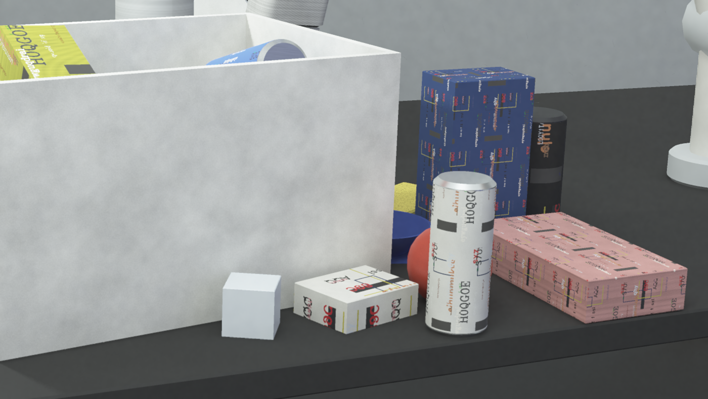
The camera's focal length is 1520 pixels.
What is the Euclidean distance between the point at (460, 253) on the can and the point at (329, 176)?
approximately 14.5 cm

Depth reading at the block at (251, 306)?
approximately 125.7 cm

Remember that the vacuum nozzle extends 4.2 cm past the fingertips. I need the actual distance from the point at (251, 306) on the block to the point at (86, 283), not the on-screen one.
approximately 13.6 cm

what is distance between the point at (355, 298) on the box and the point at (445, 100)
approximately 29.1 cm

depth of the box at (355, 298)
approximately 128.5 cm

